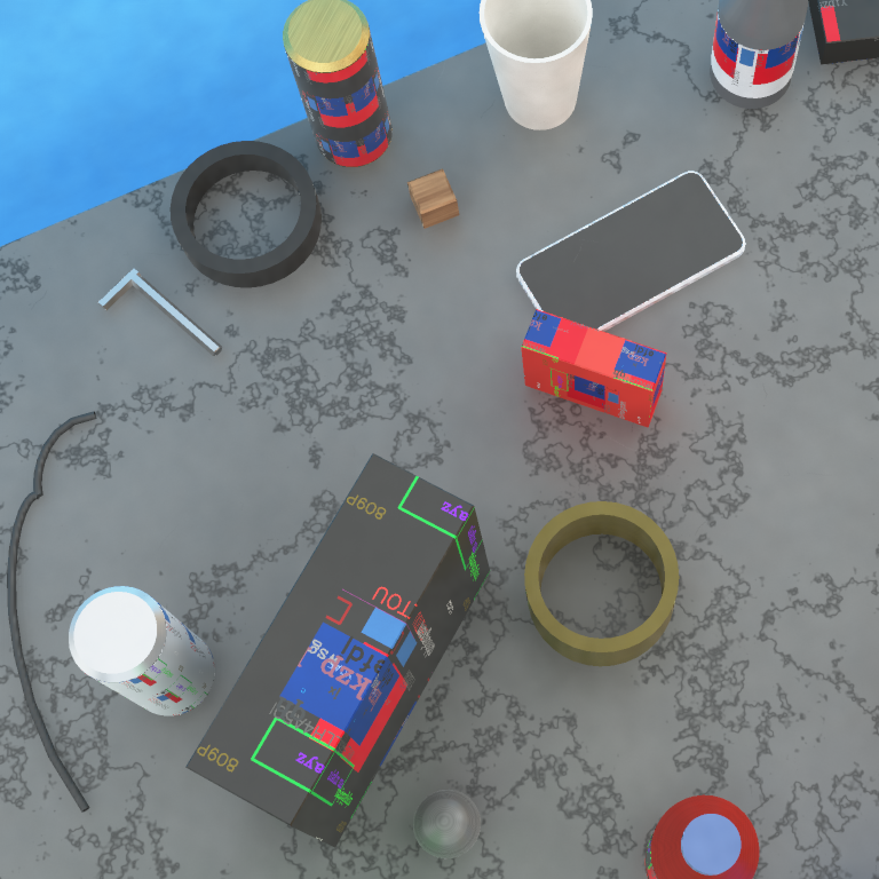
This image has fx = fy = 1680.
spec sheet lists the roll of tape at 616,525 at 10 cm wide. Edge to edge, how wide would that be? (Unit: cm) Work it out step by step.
Physical size ≈ 10.0 cm (from the question)
There's nothing to calculate: the width is 10.0 cm.
